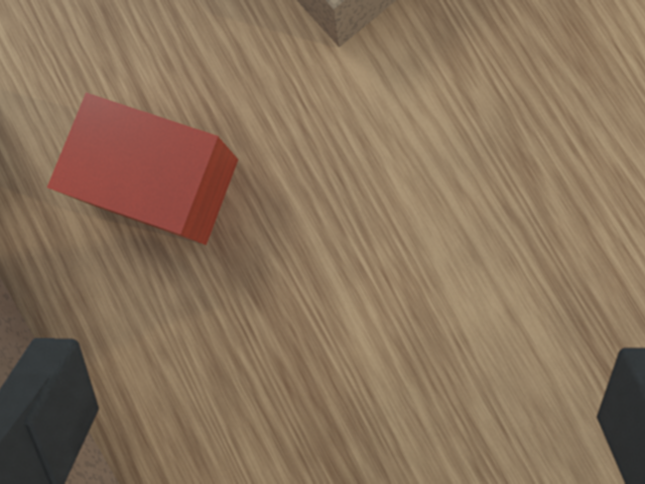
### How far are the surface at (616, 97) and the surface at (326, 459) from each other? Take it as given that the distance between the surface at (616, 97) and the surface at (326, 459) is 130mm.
130mm.

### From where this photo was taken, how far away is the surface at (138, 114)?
156mm.

